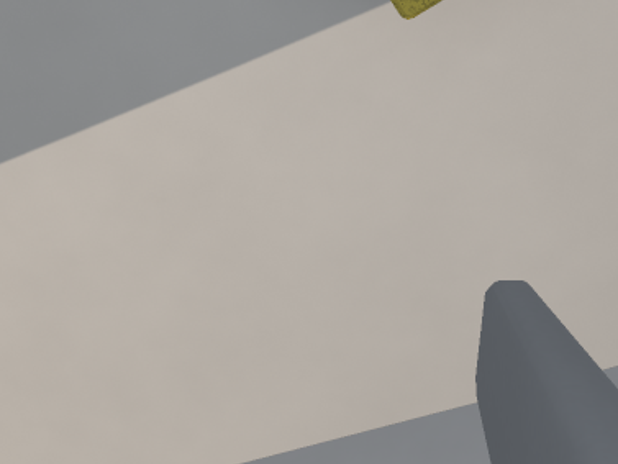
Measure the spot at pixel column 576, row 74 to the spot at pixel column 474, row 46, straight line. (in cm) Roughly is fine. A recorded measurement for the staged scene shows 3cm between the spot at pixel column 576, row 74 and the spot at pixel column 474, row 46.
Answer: 3
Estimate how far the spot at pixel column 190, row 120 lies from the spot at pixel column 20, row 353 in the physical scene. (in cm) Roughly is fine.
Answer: 10
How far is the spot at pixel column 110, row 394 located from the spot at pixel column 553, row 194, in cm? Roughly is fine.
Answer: 16
